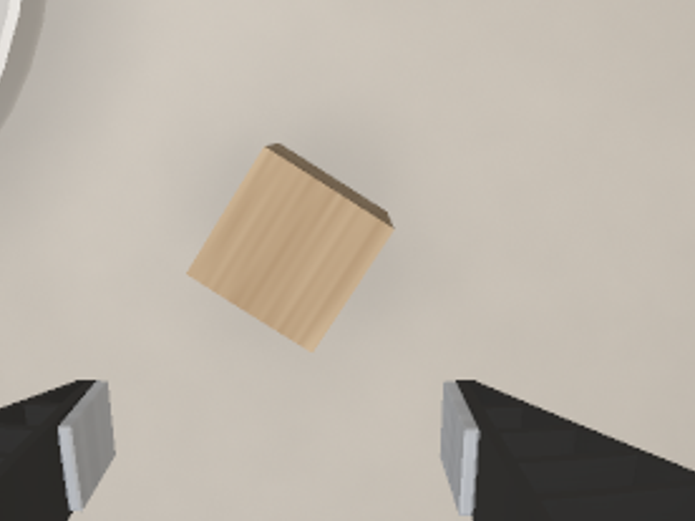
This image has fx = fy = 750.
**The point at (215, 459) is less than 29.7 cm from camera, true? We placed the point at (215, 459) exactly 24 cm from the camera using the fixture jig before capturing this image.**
Yes

